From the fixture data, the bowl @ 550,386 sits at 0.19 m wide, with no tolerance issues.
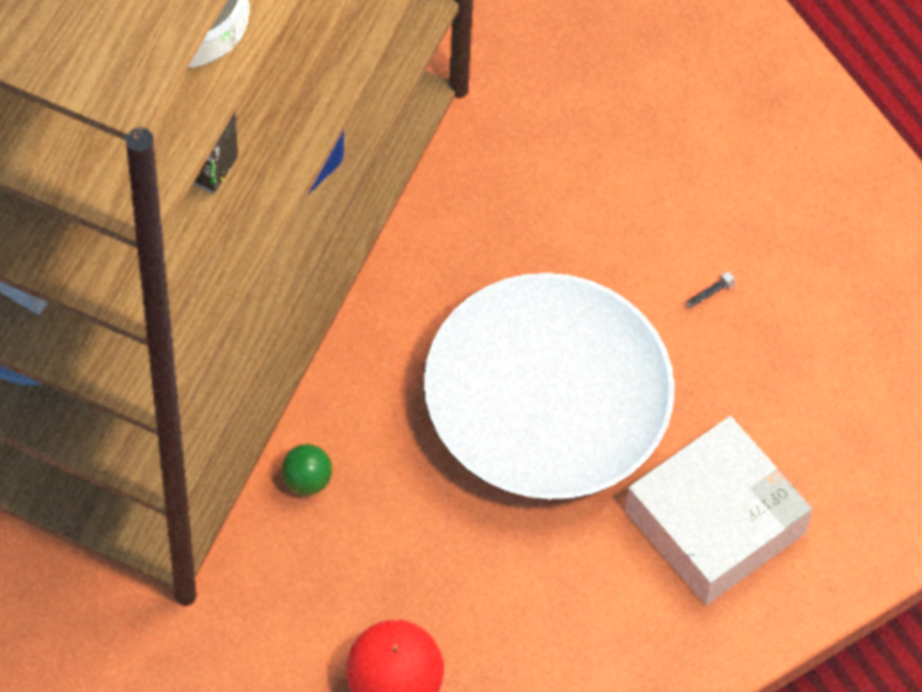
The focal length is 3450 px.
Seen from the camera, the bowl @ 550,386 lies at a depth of 2.77 m.
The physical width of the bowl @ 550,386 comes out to 0.19 m.
